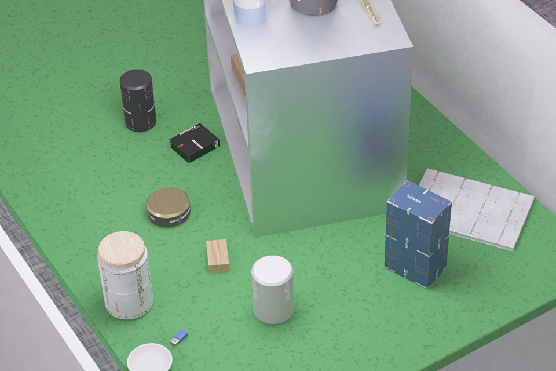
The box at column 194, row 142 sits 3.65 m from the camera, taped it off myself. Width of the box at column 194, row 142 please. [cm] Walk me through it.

Depth ≈ 365.0 cm (your figure)
Edges: (177, 152), (212, 133)
Size in the image = √((212 − 177)² + (152 − 133)²) = 40 px
Focal length ≈ 1410 px
Physical size = depth × size in the image / focal length = 365.0 × 40 / 1410 = 10.4 cm
